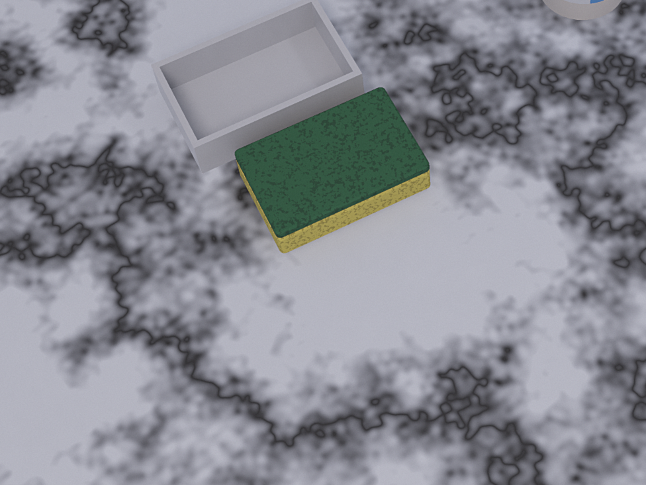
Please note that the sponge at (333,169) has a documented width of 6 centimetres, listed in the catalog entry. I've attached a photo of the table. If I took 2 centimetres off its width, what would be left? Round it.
It works out to 4 centimetres.

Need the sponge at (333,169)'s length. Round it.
9 centimetres.

